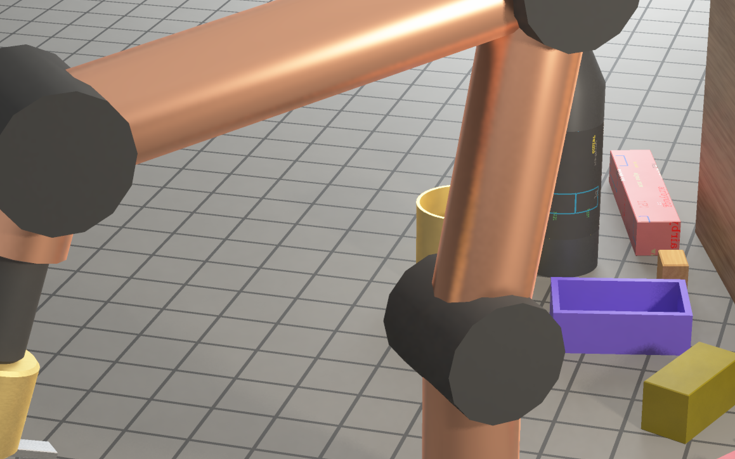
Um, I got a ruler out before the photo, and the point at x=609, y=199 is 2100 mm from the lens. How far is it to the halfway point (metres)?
1.05

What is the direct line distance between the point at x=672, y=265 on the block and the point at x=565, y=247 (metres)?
0.11

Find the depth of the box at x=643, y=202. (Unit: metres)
2

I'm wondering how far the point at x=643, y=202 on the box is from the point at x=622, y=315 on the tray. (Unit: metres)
0.27

